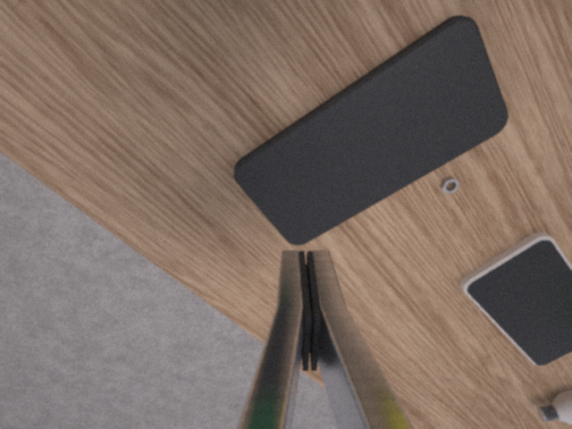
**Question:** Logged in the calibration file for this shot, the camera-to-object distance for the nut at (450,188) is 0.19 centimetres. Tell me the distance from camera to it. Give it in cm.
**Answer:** About 24.9 centimetres, going by the photo. Is 0.19 centimetres a typo?

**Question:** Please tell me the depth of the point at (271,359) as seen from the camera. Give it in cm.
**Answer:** roughly 9.7 centimetres

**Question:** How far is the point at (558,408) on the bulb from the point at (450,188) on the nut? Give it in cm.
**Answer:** roughly 28.9 centimetres

